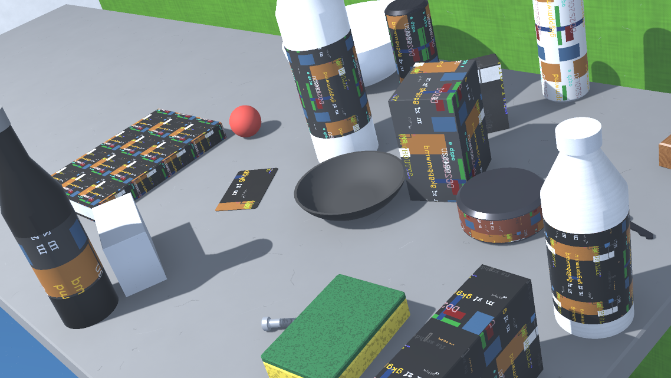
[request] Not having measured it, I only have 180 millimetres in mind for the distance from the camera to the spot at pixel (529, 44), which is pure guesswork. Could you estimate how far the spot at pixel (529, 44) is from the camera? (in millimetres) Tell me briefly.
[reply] The depth is 1094 millimetres.
